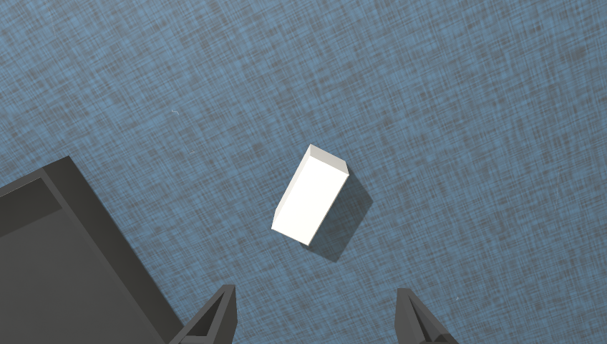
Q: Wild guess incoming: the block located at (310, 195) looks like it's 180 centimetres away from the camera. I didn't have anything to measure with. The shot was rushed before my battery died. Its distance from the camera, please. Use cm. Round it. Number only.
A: 20
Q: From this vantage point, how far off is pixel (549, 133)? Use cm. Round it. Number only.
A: 21
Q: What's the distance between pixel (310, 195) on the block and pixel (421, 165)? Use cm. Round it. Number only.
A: 7
